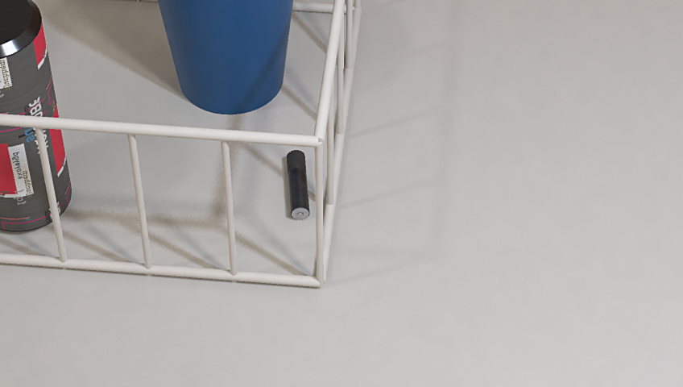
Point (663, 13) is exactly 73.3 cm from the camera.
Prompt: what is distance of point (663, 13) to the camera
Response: 73.3 cm

